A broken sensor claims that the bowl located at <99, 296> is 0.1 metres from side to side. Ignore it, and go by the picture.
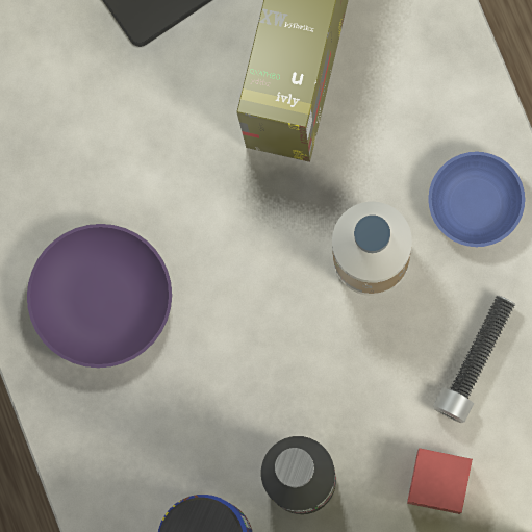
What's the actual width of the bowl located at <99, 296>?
0.13 metres
